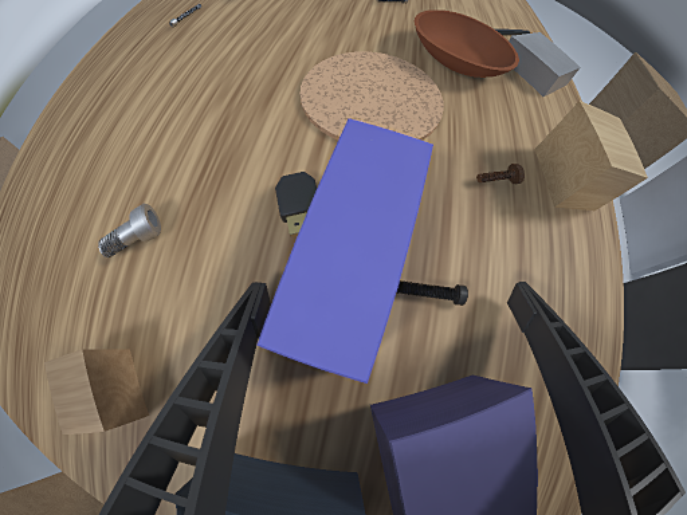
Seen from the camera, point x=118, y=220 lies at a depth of 131 mm.
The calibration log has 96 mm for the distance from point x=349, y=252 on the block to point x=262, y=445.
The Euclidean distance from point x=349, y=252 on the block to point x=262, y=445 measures 96 mm.
